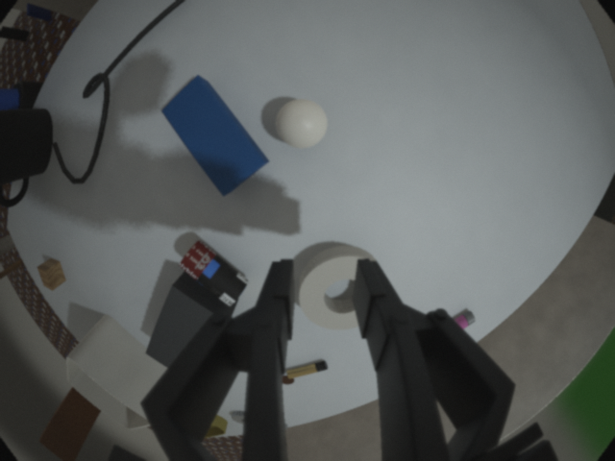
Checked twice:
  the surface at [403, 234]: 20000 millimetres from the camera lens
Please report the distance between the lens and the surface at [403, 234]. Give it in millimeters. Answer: About 170 millimetres, going by the photo. Is 20000 millimetres a typo?
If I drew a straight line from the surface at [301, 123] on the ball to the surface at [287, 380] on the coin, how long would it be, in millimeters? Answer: 258 millimetres
